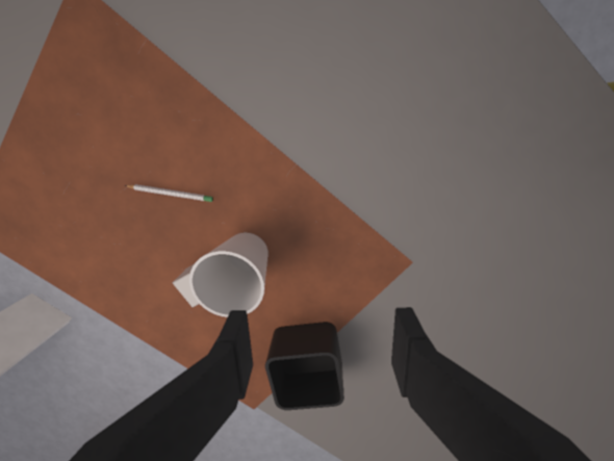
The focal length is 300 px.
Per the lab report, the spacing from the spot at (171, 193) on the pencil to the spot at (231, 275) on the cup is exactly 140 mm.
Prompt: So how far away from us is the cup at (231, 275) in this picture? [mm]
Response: 428 mm

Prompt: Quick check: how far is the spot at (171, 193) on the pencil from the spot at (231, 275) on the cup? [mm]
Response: 140 mm

